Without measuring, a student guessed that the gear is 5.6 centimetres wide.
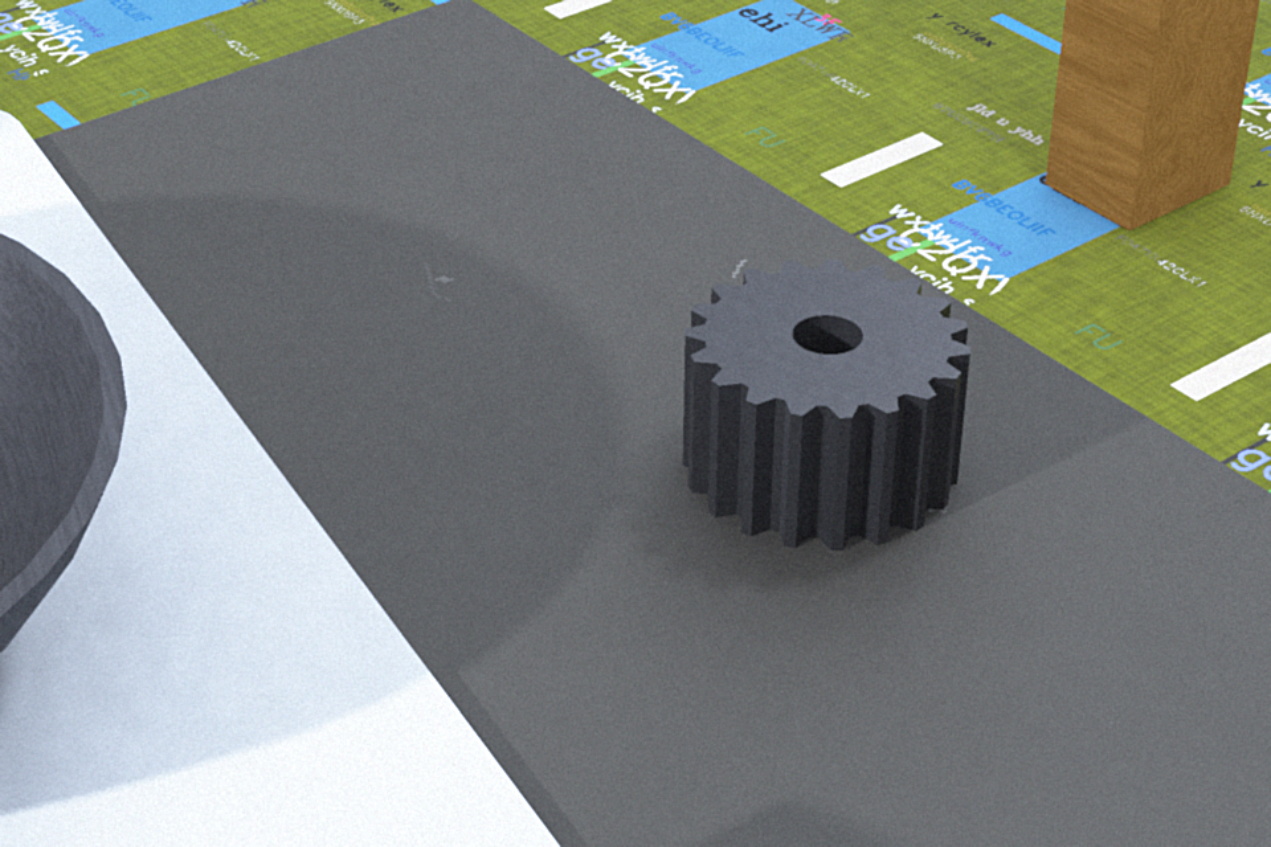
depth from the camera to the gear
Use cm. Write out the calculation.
Physical size ≈ 4.1 cm
Opposite edges: (683, 402), (964, 407)
Size in pixels = √((964 - 683)² + (407 - 402)²) = 281 px
Focal length ≈ 2530 px
Distance from the camera = focal length · physical size / size in pixels = 2530 · 4.1 / 281 = 36.9 cm
